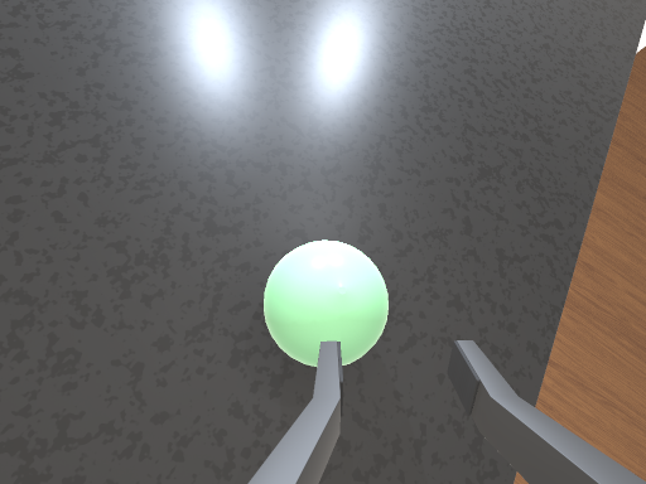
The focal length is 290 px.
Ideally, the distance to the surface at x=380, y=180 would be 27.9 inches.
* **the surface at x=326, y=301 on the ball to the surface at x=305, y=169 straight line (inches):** 5
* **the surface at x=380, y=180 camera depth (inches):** 9.3
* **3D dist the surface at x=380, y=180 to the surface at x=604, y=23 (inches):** 18
